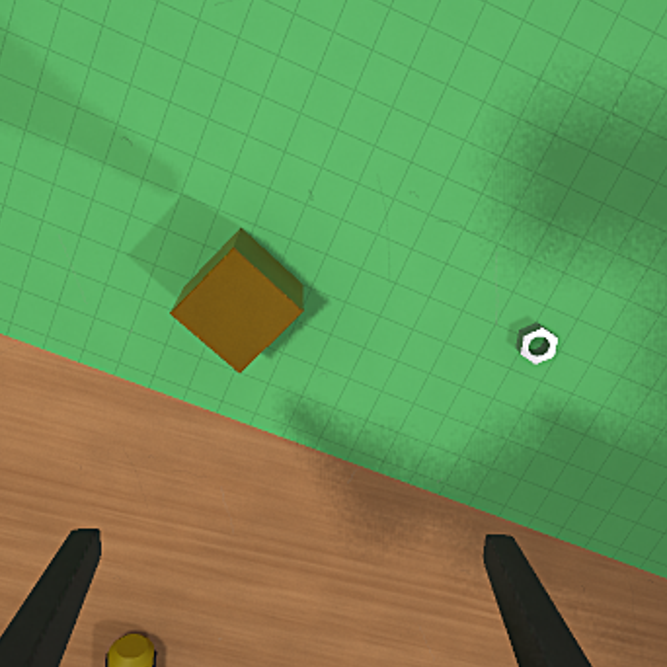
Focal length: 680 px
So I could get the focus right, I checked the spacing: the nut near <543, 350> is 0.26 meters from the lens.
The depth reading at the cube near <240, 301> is 0.218 meters.
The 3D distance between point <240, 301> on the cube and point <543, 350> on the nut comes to 0.118 meters.
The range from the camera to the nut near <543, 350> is 0.26 meters.
